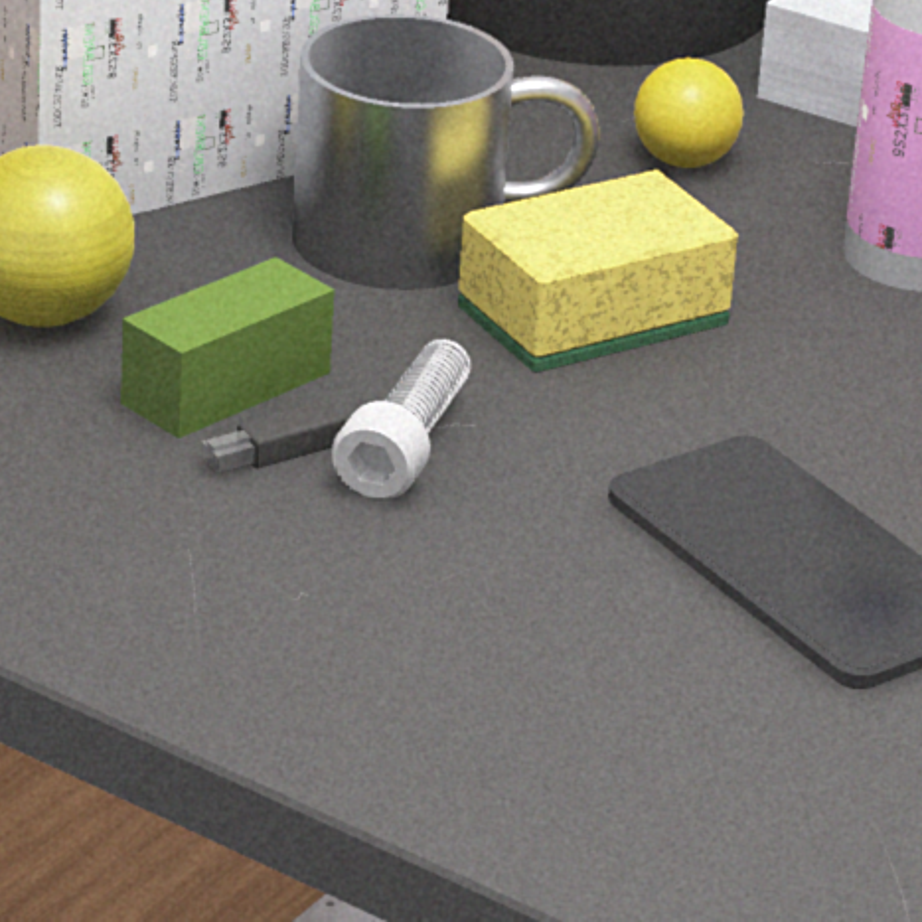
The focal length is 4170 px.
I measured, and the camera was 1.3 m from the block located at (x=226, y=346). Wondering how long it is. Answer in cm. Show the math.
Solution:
Depth = 130.0 cm (as stated)
Endpoints: (120, 390), (333, 305)
Span in pixels = sqrt((333 - 120)^2 + (390 - 305)^2) = 229 px
Actual span = depth * span in pixels / focal length = 130.0 * 229 / 4170 = 7.1 cm
